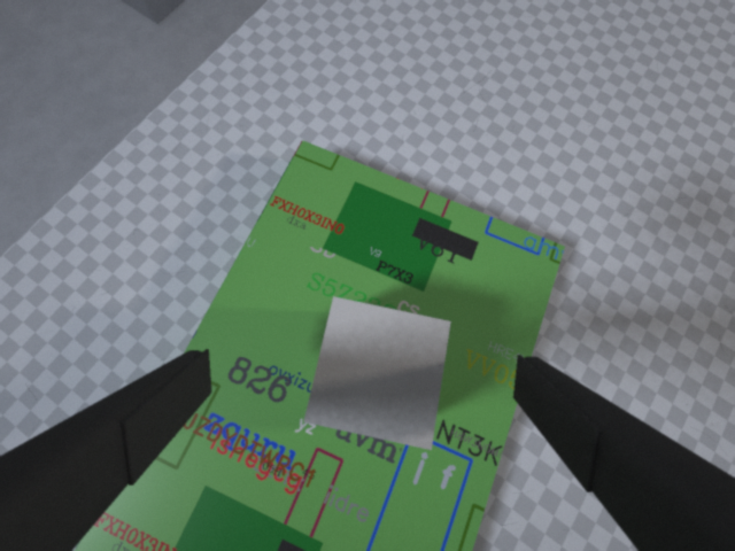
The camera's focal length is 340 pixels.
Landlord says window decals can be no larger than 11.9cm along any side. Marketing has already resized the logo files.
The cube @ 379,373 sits 12.5cm from the camera.
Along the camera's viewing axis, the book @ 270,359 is 16.9cm out.
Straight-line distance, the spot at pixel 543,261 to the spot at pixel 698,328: 11.1cm.
